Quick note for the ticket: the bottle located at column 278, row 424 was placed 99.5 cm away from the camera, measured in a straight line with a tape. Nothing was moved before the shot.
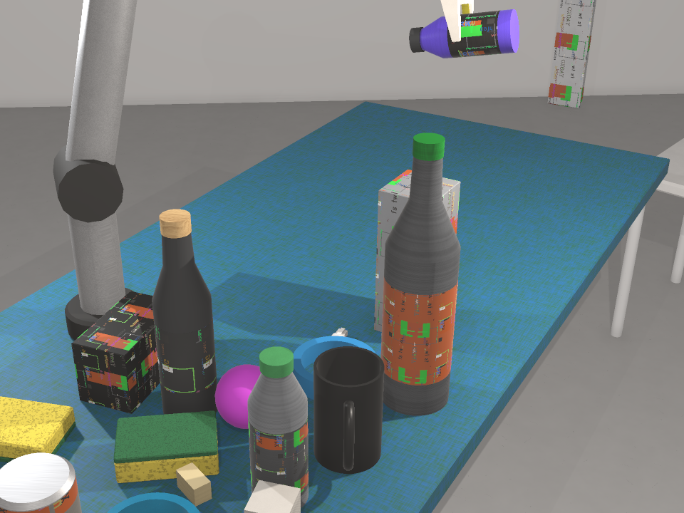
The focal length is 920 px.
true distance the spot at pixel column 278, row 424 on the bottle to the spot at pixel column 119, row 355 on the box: 28.8 cm.
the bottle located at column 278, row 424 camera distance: 99.5 cm.
